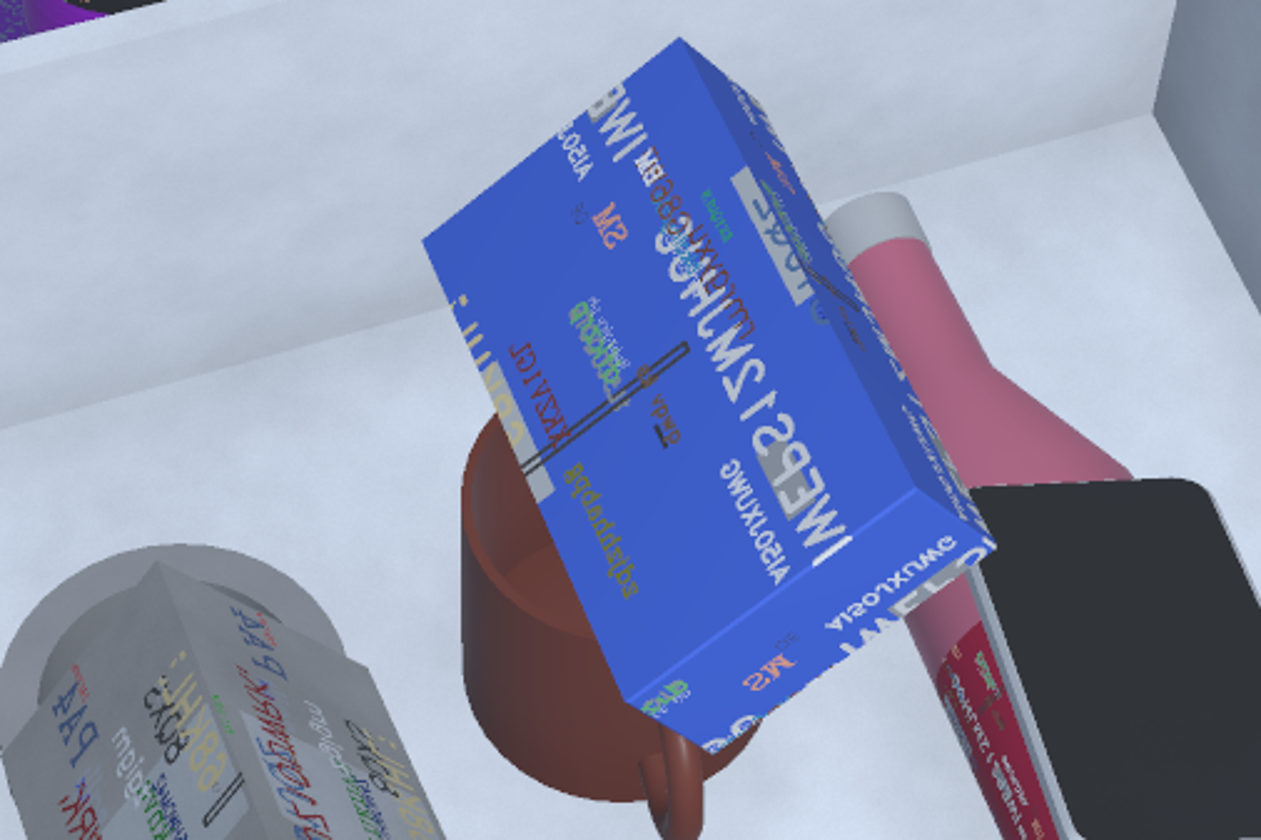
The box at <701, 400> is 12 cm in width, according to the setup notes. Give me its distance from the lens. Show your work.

True span = 12.0 cm (given)
Endpoints: (529, 485), (865, 305)
Span in the image = sqrt((865 - 529)**2 + (485 - 305)**2) = 381 px
Focal length ~ 4120 px
Depth = focal length * true span / span in the image = 4120 * 12.0 / 381 = 129.8 cm
